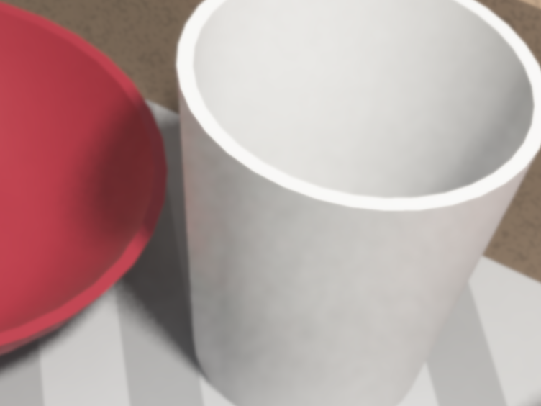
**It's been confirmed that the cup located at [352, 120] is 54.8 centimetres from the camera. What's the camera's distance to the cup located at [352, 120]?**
54.8 centimetres

